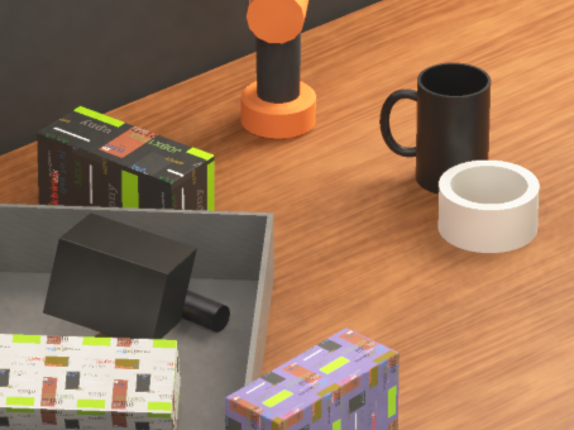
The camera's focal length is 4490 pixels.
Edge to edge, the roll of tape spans 0.1 m.
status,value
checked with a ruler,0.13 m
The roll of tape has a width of 0.13 m.
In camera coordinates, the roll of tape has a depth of 5.9 m.
